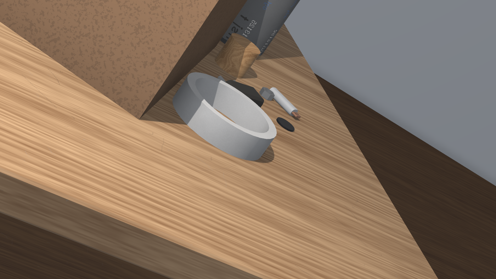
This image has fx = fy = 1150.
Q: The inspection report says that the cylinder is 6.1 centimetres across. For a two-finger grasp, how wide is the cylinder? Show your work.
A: Real size ≈ 6.1 cm (as stated)
There's nothing to calculate: the width is 6.1 cm.
